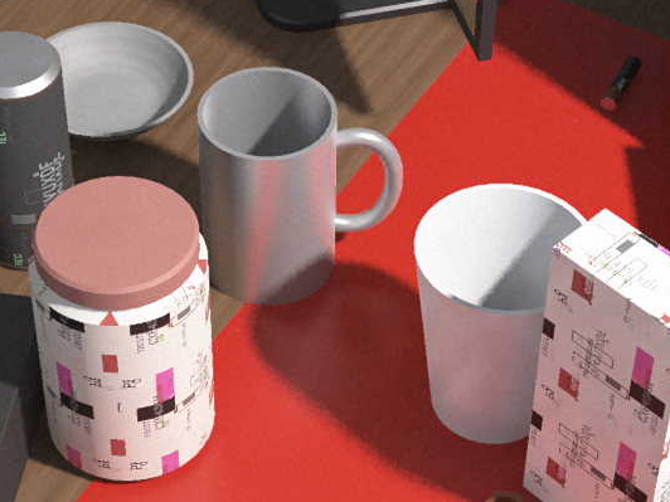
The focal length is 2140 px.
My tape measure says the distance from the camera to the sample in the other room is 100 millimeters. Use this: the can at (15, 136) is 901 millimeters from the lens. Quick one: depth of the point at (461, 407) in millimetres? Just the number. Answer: 880
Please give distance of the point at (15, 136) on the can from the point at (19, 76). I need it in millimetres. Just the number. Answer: 27
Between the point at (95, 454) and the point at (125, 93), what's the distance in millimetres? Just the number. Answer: 238
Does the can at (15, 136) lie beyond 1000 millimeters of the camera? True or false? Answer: false
